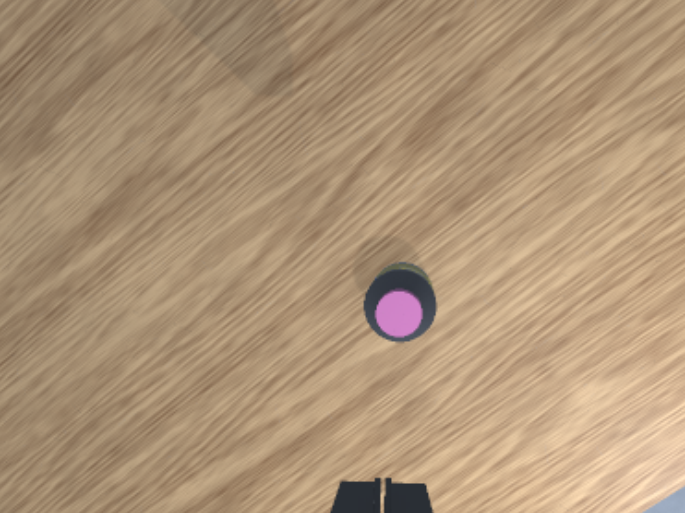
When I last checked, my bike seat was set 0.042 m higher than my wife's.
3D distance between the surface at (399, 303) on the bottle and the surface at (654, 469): 0.29 m
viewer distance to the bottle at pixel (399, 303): 0.36 m
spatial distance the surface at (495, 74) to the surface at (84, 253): 0.37 m
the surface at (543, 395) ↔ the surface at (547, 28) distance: 0.29 m
